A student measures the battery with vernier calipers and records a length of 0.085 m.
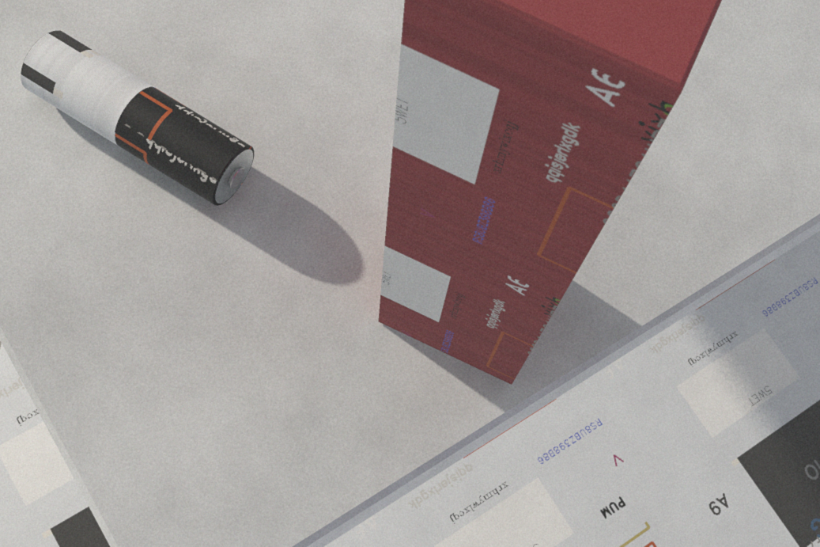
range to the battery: 0.359 m
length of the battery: 0.085 m
